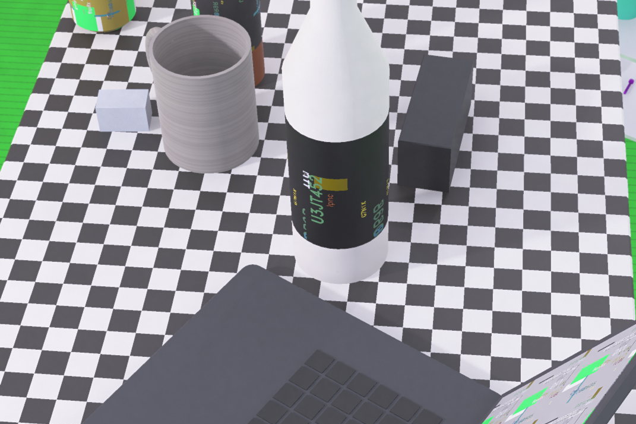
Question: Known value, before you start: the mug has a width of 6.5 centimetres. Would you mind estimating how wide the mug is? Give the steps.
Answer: Real span ≈ 6.5 cm (from the question)
There's nothing to calculate: the width is 6.5 cm.
